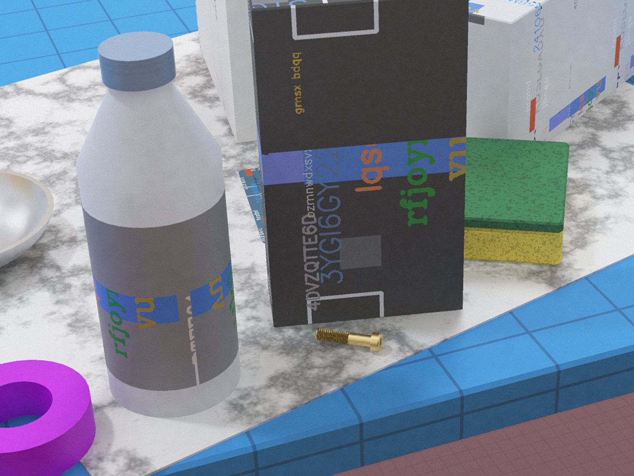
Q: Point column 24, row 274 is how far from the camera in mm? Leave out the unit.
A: 688
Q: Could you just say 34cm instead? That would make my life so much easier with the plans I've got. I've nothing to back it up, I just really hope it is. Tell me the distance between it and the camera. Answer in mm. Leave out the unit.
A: 688
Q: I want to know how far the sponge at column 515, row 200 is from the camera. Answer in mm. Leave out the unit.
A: 682
